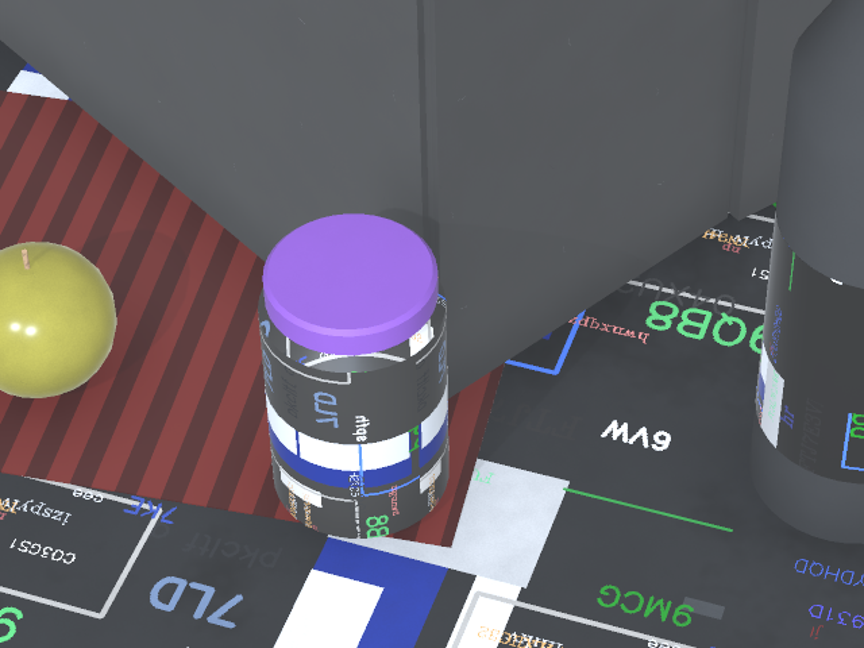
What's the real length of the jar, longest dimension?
144 millimeters

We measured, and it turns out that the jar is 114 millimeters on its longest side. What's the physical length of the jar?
114 millimeters

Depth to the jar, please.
834 millimeters

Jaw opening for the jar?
60 millimeters

